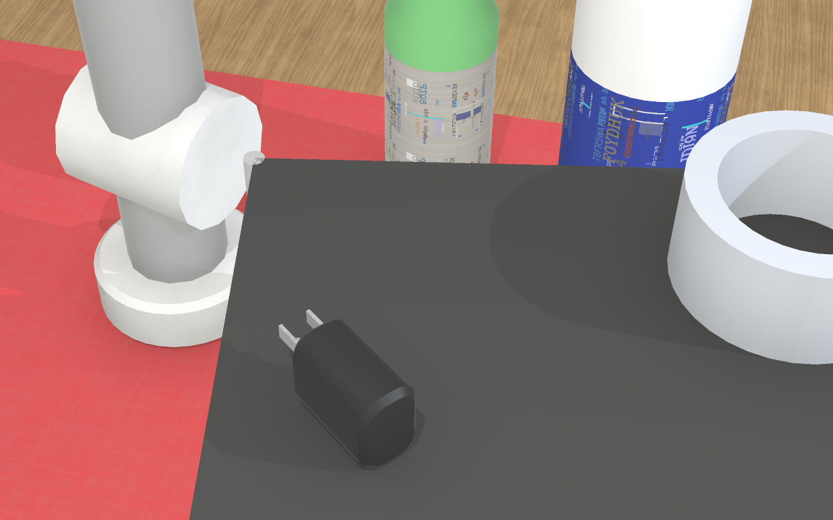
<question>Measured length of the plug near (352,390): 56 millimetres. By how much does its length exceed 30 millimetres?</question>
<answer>26 millimetres.</answer>
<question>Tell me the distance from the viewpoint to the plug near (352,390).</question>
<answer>465 millimetres.</answer>
